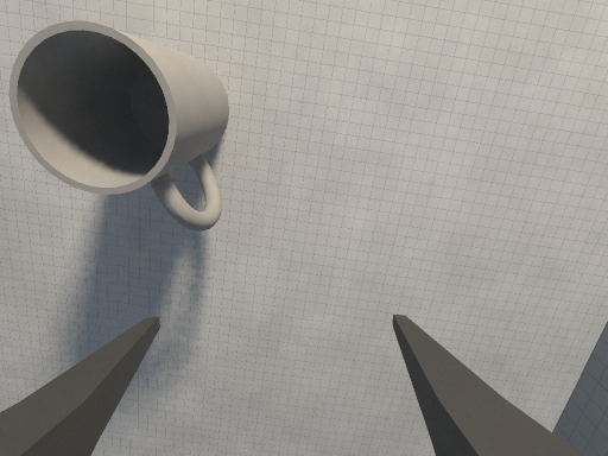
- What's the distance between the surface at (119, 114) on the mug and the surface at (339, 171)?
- approx 0.142 metres
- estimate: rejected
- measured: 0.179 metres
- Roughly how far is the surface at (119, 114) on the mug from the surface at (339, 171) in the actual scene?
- I get 0.179 metres.
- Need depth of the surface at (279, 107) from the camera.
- Depth: 0.306 metres.
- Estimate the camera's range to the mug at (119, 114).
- That's 0.283 metres.
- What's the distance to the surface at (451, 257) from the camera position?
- It's 0.348 metres away.
